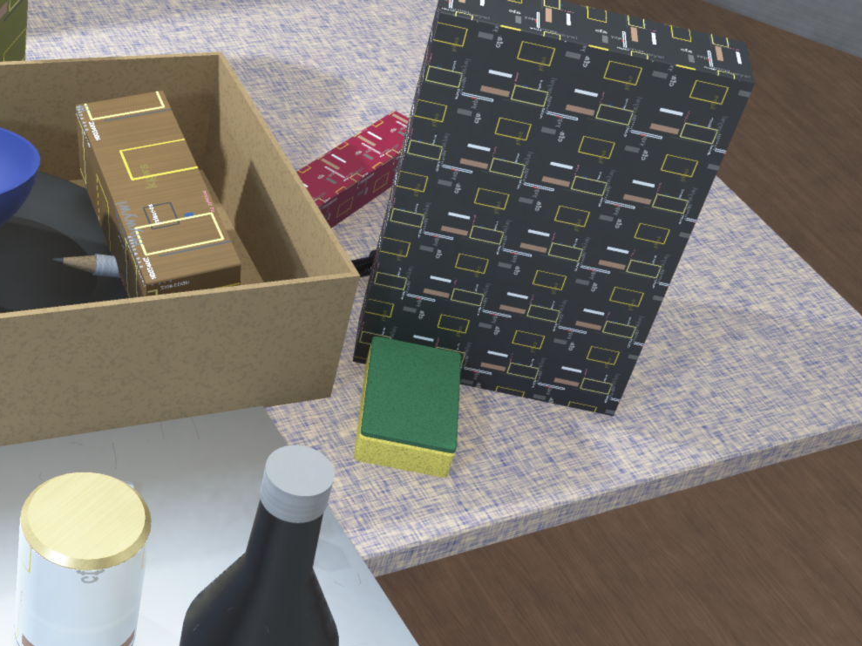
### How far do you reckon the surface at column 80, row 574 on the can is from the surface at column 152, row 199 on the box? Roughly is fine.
Around 0.35 m.

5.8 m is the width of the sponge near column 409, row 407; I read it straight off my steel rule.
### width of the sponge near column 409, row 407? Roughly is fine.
Roughly 0.07 m. The 5.8 m figure must have the wrong number or unit.

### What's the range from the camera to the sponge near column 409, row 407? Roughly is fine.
Around 1.07 m.

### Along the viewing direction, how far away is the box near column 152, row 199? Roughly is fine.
Around 1.06 m.

